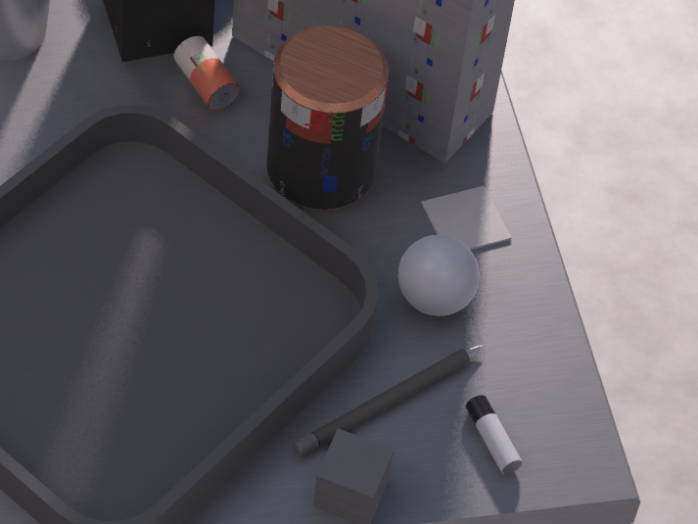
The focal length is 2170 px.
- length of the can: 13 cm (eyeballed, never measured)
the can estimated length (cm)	12
